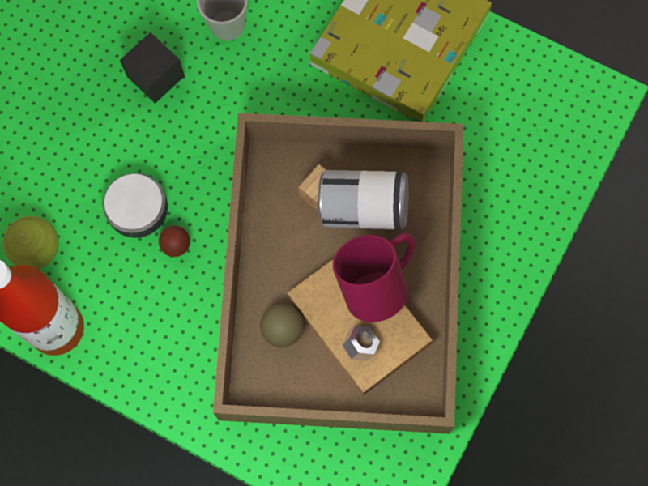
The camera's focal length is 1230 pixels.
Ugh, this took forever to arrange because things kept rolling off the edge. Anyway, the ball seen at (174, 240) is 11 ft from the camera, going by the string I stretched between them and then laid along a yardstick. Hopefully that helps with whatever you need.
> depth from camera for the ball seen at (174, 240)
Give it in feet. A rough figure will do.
11 ft
